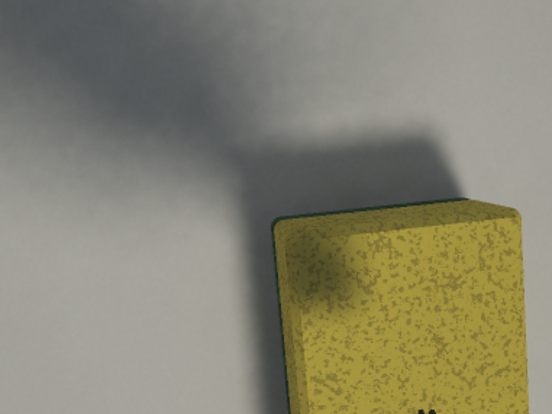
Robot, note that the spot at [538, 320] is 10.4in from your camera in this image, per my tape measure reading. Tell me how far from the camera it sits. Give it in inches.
10.4in
